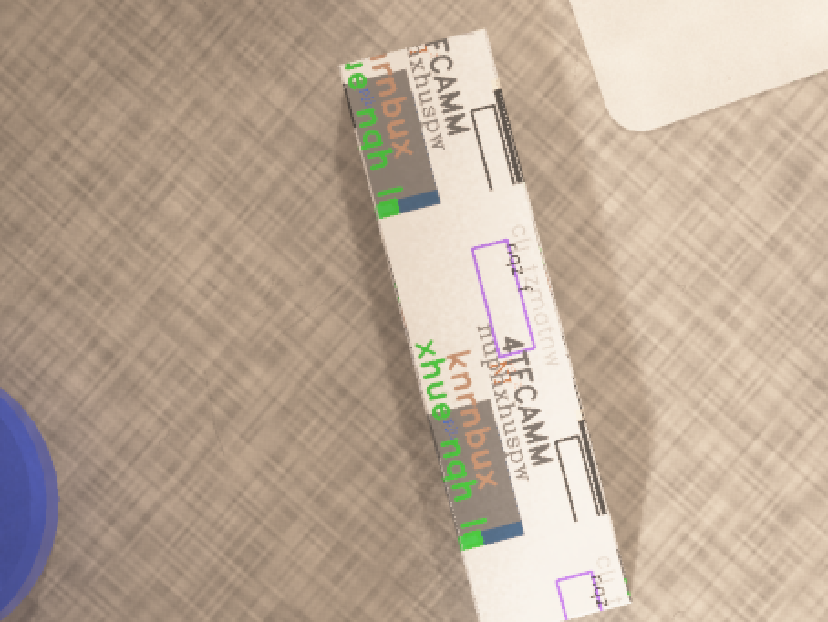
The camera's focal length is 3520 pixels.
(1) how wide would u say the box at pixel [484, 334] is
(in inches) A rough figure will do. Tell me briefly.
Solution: roughly 2 inches
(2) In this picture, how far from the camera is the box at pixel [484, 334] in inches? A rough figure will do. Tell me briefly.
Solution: Roughly 42 inches.
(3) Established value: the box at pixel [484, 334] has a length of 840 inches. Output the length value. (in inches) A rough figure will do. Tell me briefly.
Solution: That 840 inches doesn't fit this picture. I'd estimate 7 inches.
